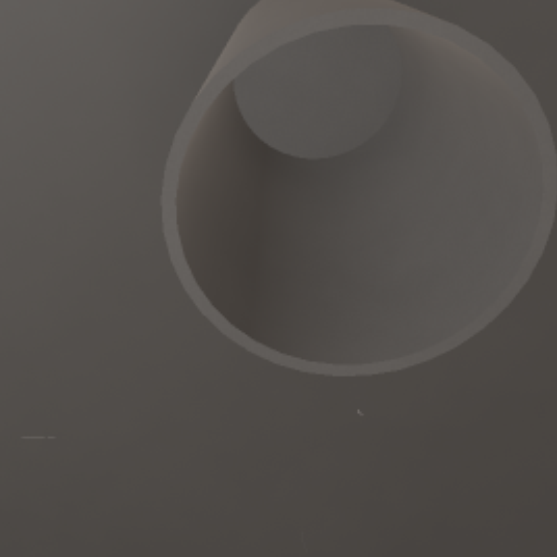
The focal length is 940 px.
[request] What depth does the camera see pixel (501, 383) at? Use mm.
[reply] In camera coordinates, pixel (501, 383) has a depth of 343 mm.
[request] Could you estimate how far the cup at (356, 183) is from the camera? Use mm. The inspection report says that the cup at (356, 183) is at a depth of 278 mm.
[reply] The camera sees the cup at (356, 183) at a depth of 278 mm.
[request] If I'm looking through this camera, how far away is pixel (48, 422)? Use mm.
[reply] Measured from the camera, pixel (48, 422) is 342 mm away.
